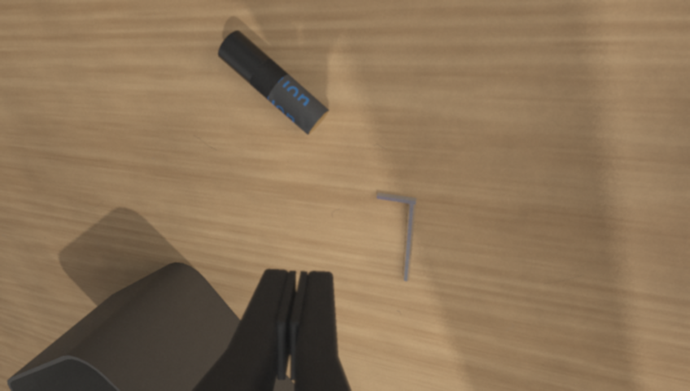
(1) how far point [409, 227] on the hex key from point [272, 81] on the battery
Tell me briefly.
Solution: Close to 0.089 meters.
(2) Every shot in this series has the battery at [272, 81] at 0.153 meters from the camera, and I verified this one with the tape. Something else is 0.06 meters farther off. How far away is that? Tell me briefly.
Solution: It works out to 0.213 meters.
